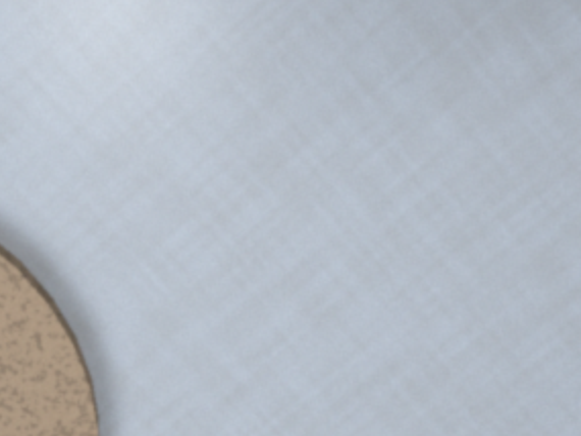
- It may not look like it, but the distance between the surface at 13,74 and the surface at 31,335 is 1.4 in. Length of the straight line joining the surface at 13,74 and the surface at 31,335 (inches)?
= 1.4
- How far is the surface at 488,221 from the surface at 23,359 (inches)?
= 2.6
